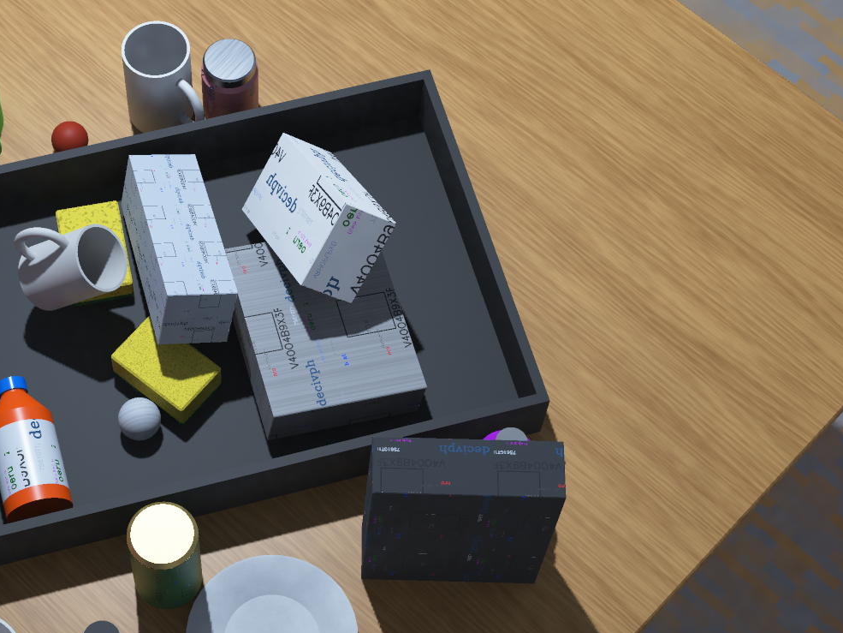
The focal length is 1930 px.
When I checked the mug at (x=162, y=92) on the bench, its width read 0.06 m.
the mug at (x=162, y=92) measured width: 0.06 m
